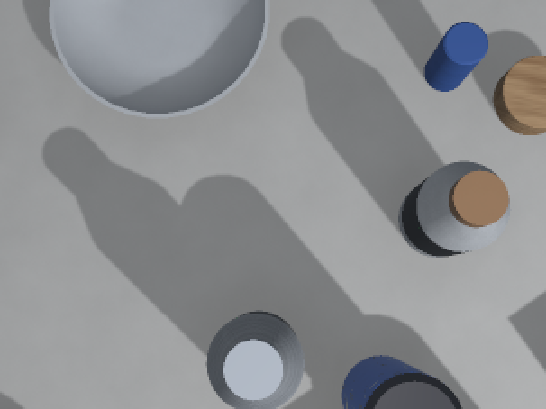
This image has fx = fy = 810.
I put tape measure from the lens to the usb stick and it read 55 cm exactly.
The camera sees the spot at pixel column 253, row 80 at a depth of 56.8 cm.
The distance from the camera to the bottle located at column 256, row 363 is 40.6 cm.
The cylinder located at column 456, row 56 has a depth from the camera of 50 cm.
